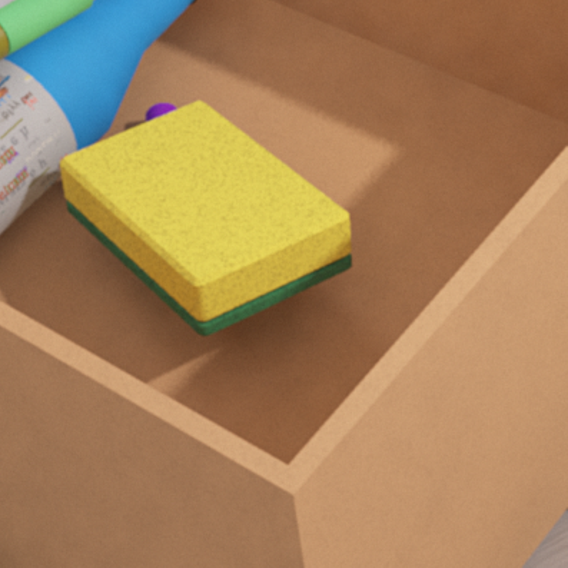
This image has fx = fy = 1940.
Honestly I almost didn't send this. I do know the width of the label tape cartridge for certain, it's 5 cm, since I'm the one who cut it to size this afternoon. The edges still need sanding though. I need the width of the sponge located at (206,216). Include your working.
Depth ≈ 73.6 cm
Endpoints: (142, 281), (265, 150)
Apparent size = √((265 - 142)² + (281 - 150)²) = 180 px
Actual size = depth · apparent size / focal length = 73.6 · 180 / 1940 = 6.8 cm
